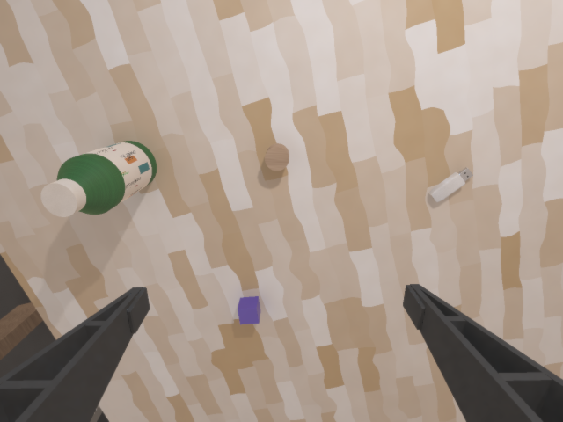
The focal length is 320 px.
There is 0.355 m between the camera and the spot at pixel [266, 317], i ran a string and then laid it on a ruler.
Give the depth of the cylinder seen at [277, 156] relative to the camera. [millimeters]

273

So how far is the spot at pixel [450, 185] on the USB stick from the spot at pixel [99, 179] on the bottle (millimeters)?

283

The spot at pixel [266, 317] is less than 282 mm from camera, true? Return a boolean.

False

